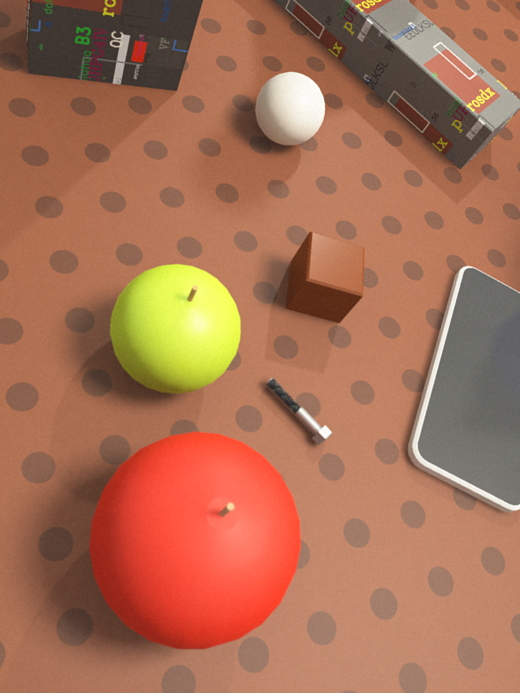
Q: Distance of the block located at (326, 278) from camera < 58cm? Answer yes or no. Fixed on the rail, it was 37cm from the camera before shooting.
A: Yes.
